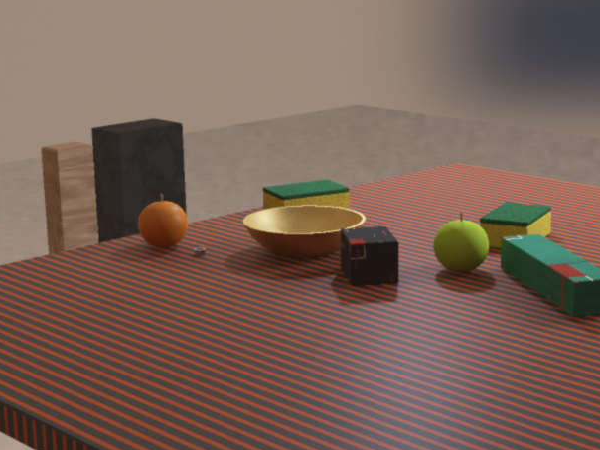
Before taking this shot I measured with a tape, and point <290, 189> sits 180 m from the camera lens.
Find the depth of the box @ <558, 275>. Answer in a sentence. Its depth is about 132.5 cm.
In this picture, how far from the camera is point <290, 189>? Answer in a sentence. I think there's been a mix-up: it looks like 175.9 cm, not 180 m.
